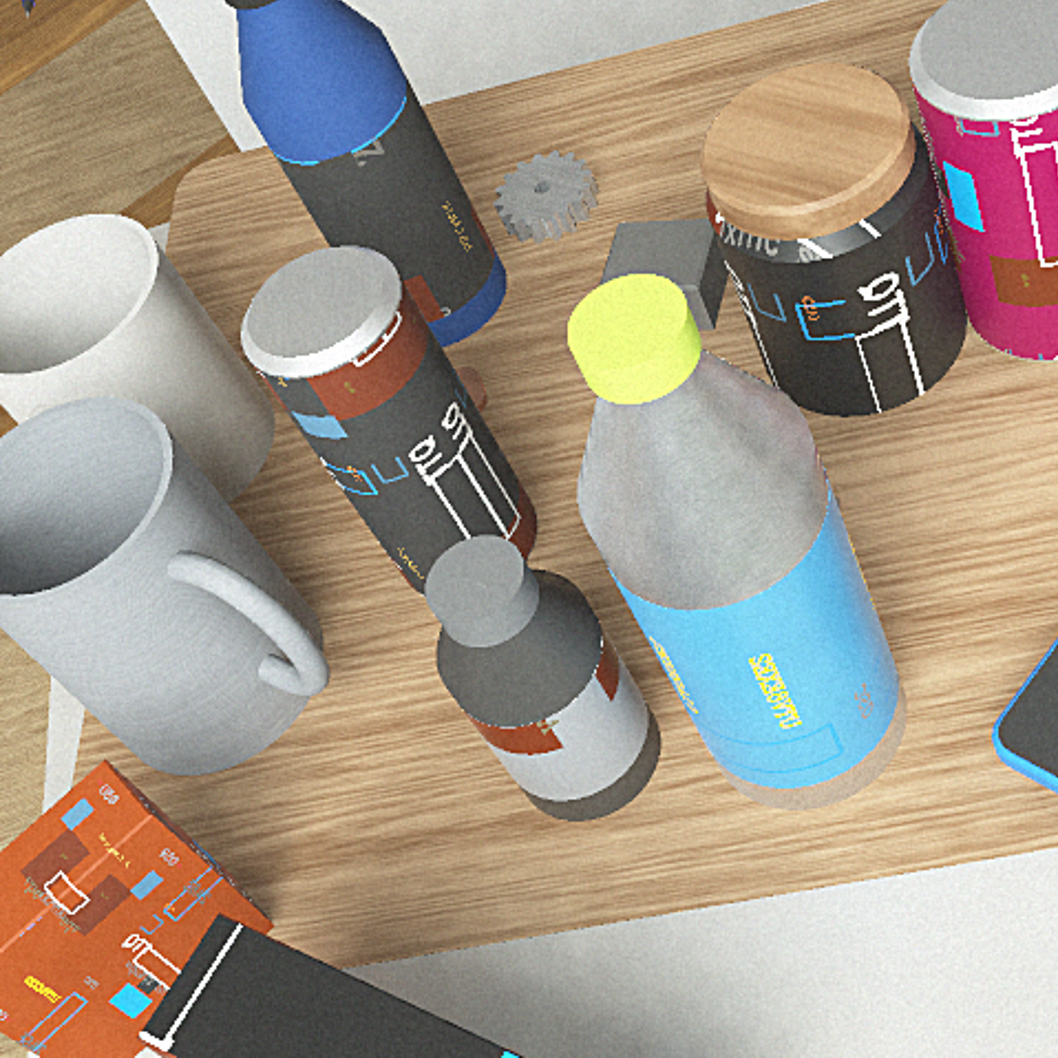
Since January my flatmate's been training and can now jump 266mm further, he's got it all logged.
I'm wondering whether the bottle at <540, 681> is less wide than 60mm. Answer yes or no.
yes

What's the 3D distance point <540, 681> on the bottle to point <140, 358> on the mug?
224mm

